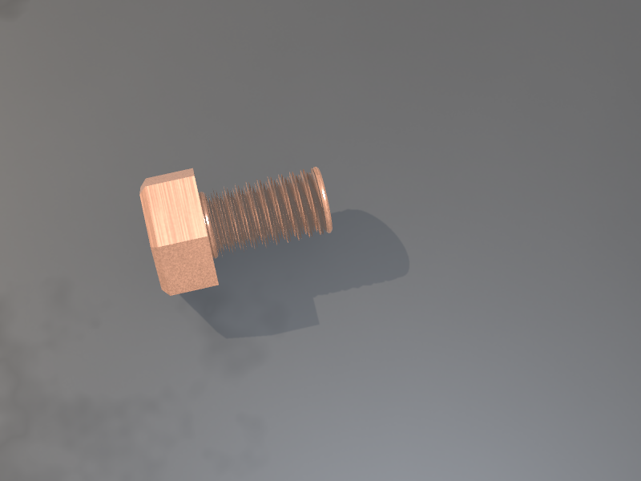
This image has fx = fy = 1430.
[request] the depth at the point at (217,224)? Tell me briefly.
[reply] Close to 15.6 in.
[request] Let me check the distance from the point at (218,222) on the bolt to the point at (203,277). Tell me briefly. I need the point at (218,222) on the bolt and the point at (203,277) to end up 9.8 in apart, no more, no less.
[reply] approx 0.6 in
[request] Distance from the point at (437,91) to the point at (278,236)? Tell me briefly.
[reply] About 2.9 in.
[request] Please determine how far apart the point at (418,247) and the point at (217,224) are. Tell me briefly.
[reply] roughly 2.4 in
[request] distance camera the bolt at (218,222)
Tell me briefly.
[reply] Somewhere near 15.6 in.
